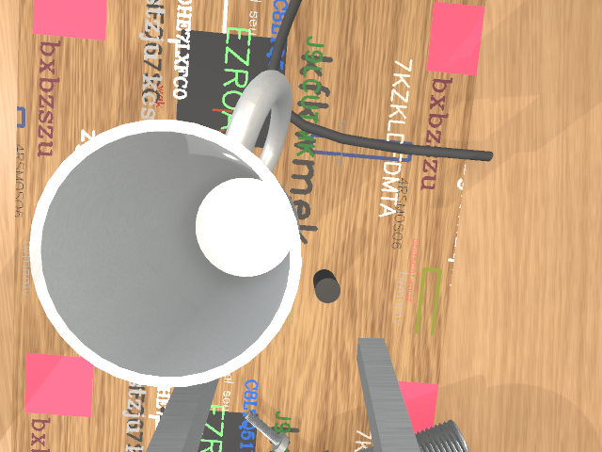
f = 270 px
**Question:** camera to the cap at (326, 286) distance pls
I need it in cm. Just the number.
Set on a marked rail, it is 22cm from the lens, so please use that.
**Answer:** 22

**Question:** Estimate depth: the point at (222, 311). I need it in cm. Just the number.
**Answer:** 16.3

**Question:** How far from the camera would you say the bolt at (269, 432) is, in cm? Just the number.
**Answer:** 25

